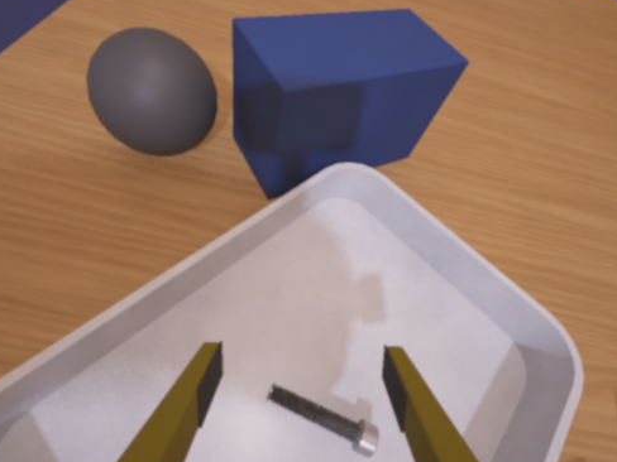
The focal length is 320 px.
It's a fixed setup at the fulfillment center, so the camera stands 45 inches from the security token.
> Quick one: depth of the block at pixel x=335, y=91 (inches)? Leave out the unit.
6
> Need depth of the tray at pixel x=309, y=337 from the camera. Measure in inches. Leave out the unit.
6
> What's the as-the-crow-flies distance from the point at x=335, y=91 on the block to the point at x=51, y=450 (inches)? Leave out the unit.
7
